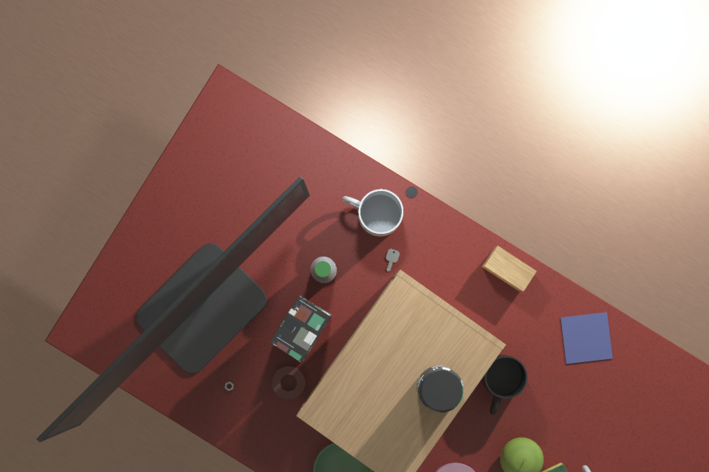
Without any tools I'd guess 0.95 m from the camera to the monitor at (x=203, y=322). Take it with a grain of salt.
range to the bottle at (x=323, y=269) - 2.93 m
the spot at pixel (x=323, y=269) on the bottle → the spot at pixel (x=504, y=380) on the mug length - 0.42 m
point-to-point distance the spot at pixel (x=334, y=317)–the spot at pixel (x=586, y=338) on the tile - 0.49 m
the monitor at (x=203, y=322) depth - 3.03 m
